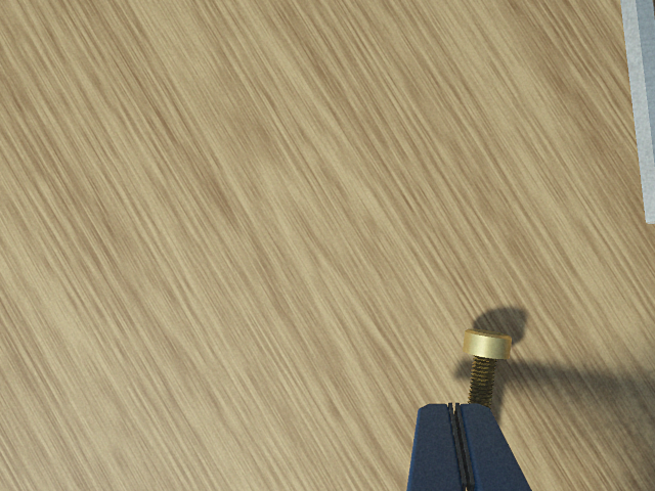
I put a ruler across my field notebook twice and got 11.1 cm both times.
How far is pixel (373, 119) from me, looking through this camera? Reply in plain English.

Measured from the camera, pixel (373, 119) is 14.9 cm away.

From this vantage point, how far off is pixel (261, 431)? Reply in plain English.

The camera depth at pixel (261, 431) is 14.9 cm.

